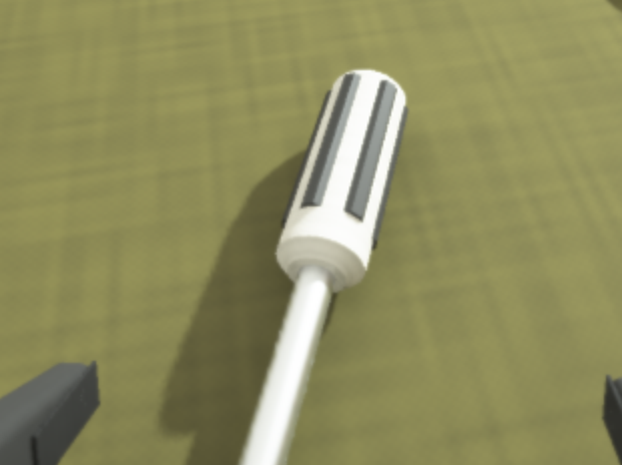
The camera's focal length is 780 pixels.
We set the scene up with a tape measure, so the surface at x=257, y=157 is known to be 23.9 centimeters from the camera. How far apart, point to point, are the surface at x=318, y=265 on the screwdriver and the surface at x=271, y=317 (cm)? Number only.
2.1

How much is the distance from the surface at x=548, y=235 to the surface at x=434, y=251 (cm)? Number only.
3.2

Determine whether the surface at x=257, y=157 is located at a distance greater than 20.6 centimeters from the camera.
yep

